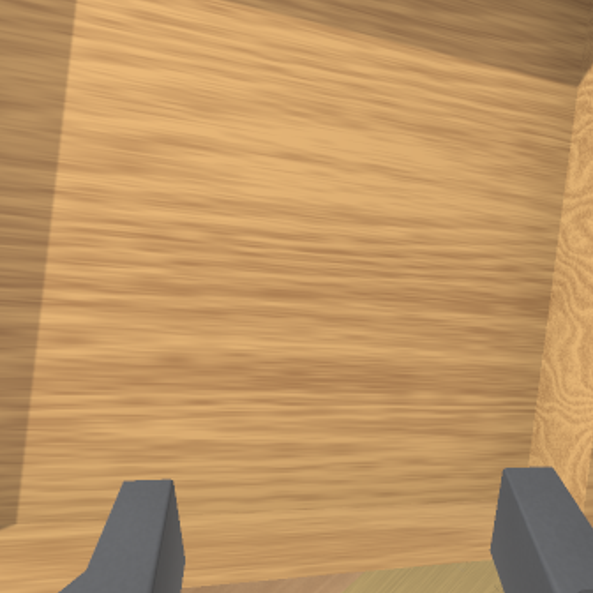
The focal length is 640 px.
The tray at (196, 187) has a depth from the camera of 22.2cm.
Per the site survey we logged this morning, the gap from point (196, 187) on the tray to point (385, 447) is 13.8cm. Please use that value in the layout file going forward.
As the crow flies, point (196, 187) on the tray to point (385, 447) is 13.8cm.
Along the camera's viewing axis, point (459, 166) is 27.6cm out.
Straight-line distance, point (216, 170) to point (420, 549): 16.4cm.
